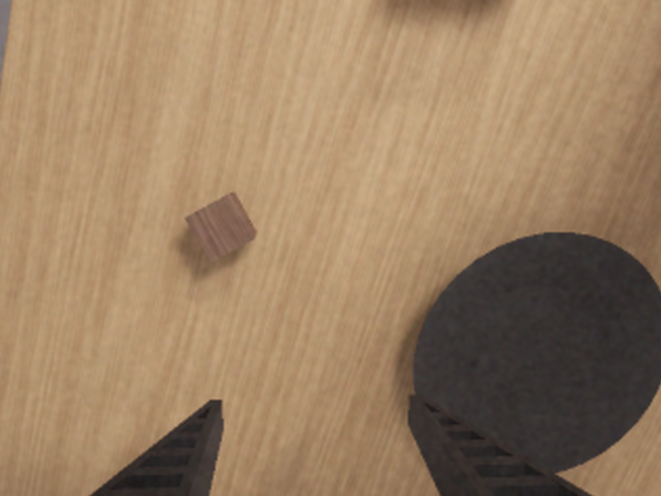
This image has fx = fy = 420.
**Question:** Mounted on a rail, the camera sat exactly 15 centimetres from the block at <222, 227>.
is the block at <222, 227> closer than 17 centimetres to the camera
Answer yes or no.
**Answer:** yes

